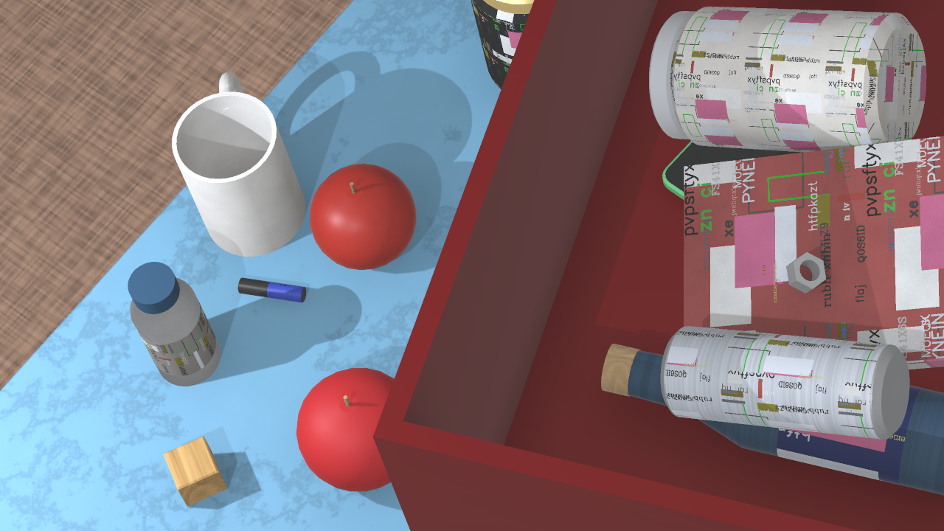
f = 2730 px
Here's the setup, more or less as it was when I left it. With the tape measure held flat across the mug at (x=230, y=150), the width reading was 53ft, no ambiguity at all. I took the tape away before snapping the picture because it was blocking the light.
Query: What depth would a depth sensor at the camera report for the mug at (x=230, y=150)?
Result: It's 5.9ft away.
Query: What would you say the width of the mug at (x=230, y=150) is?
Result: 53ft can't be right. It looks like about 0.2ft.
